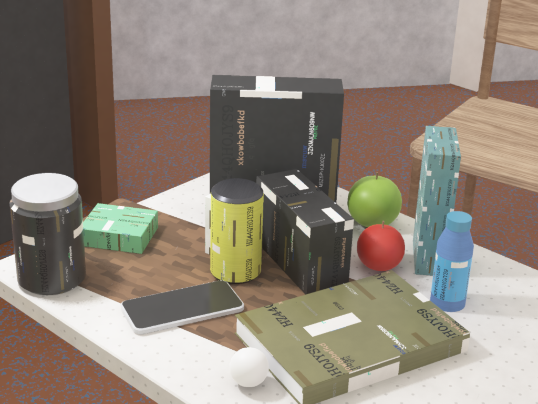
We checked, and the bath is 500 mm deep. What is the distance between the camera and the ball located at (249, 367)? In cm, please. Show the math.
Real size: about 4.1 cm
Edge pixels: (229, 367), (268, 367)
Apparent size = 268 - 229 = 39 px
Focal length: about 1000 px
Depth = focal length * real size / apparent size = 1000 * 4.1 / 39 = 105.1 cm
